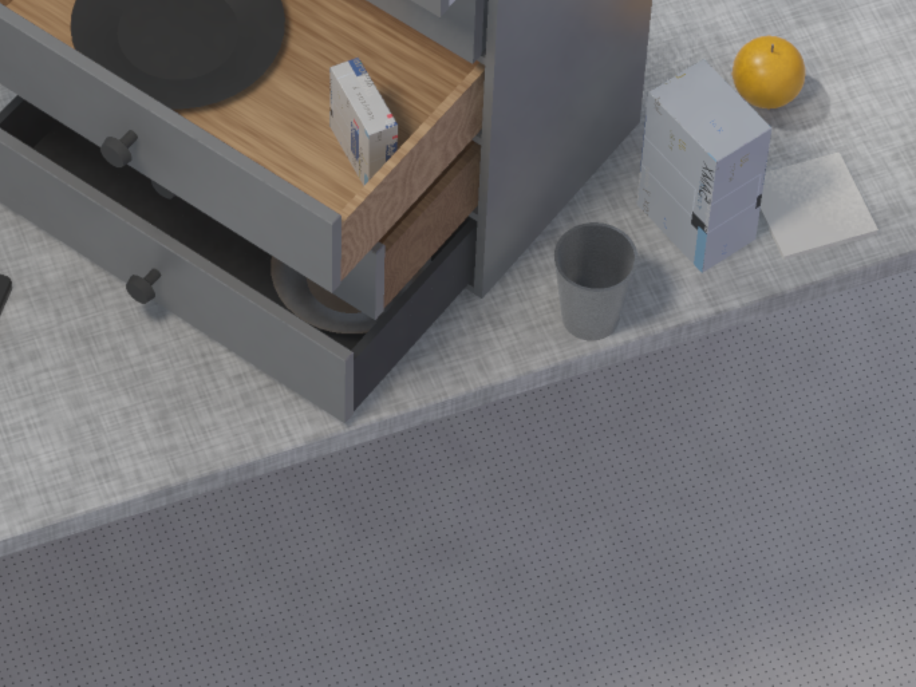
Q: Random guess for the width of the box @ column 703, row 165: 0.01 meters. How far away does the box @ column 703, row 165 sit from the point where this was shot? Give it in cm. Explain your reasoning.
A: Actual span ≈ 11.4 cm
Endpoints: (642, 159), (765, 172)
Span in pixels = sqrt((765 - 642)^2 + (172 - 159)^2) = 124 px
Focal length ≈ 4090 px
Distance = focal length * actual span / span in pixels = 4090 * 11.4 / 124 = 376.0 cm
